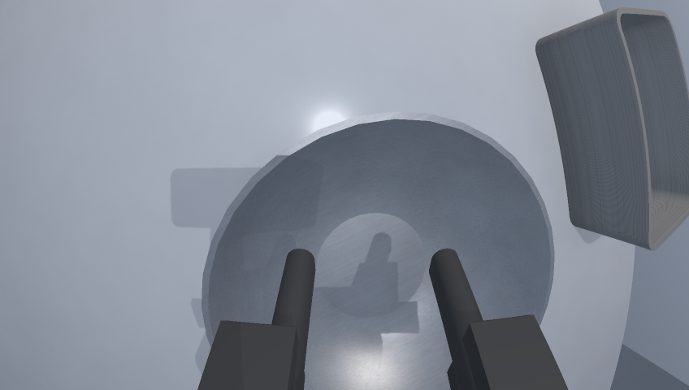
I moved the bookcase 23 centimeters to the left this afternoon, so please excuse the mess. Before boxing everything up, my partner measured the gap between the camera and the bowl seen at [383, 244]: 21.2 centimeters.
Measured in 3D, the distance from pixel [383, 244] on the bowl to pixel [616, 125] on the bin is 18.7 centimeters.
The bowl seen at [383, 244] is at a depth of 21.2 centimeters.
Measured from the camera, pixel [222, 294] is 14.8 centimeters away.
